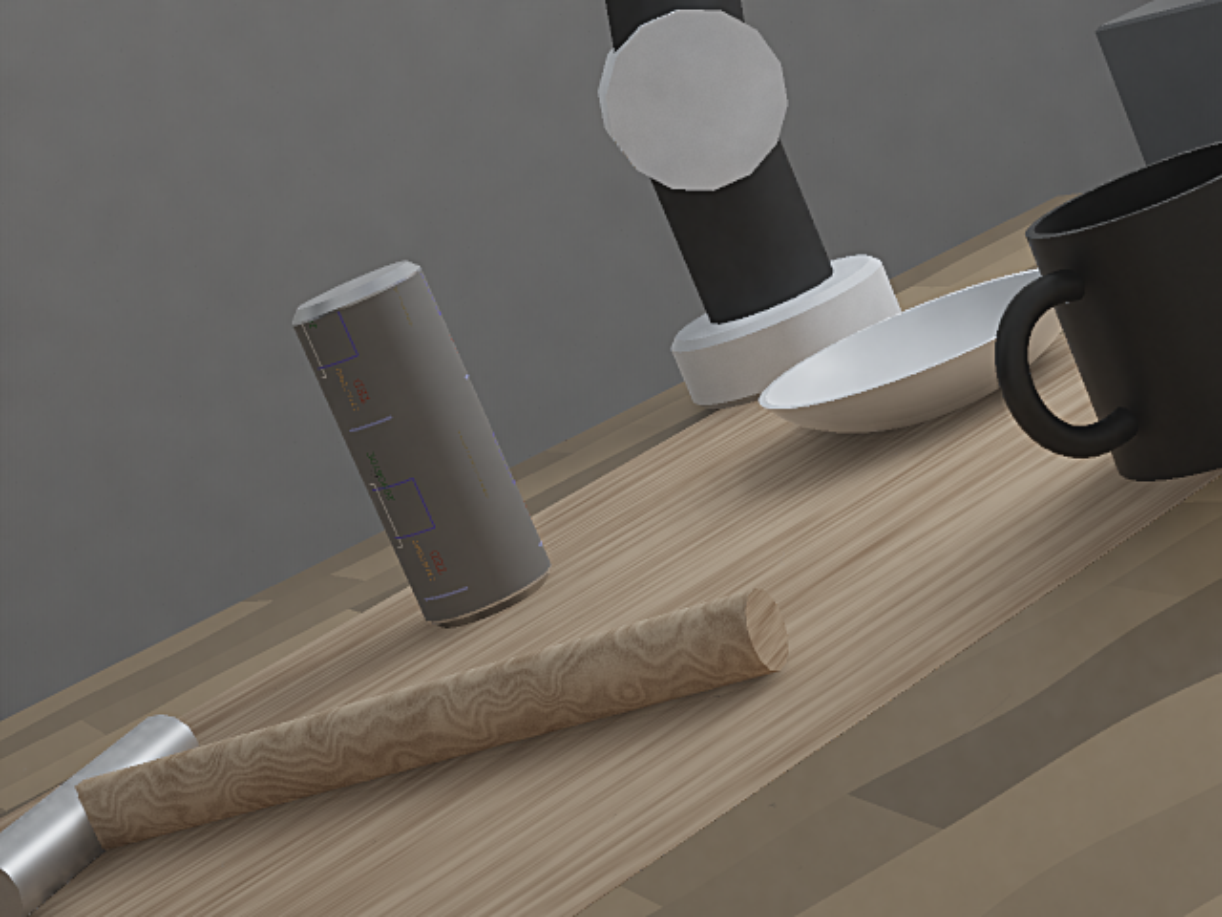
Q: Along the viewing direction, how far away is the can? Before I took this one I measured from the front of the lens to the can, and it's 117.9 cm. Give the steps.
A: Distance from the camera = 117.9 cm (given)
Answer: 117.9 cm
